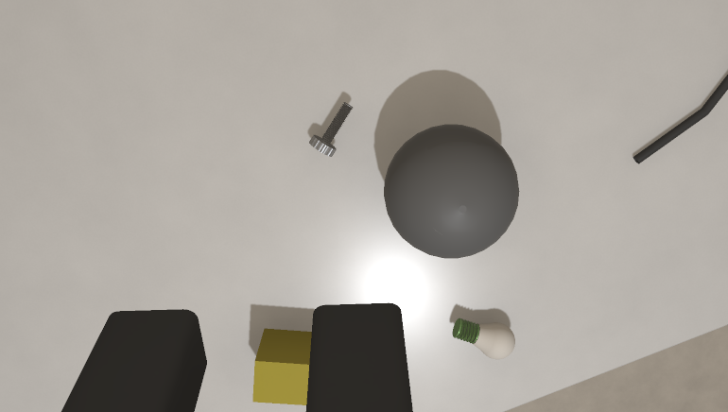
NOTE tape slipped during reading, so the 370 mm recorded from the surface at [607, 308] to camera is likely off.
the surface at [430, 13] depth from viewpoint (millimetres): 312
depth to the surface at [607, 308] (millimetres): 358
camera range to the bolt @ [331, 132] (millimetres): 317
